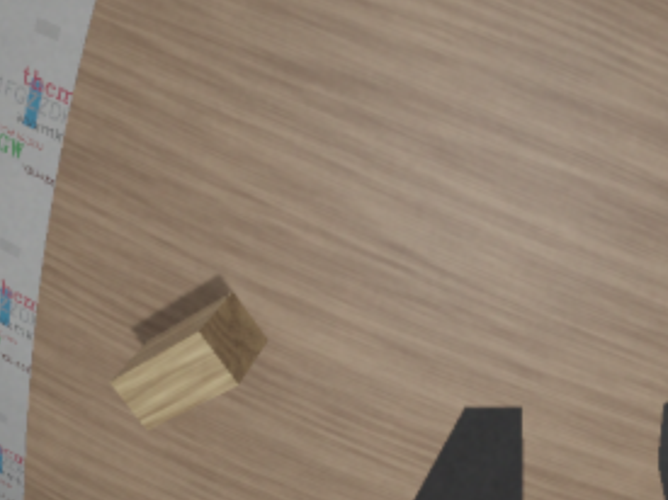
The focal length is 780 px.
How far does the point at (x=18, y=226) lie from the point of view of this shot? Looks like 1271 mm.
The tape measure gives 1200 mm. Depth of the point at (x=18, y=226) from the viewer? The camera is 1200 mm from the point at (x=18, y=226).
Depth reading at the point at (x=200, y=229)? 360 mm.
